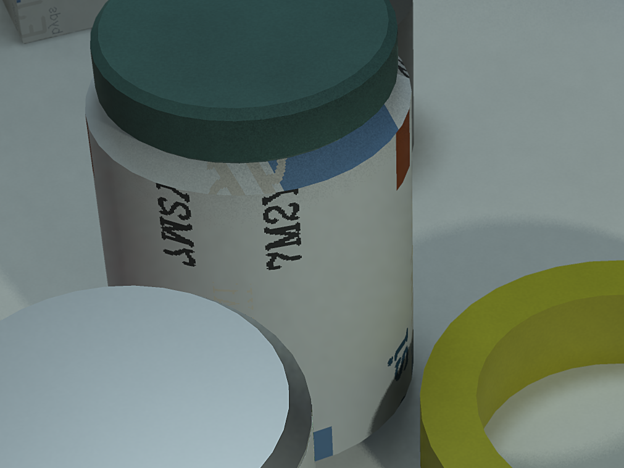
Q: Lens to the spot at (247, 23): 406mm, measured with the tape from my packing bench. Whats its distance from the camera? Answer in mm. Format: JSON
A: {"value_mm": 406}
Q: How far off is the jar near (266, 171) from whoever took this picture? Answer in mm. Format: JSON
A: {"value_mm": 392}
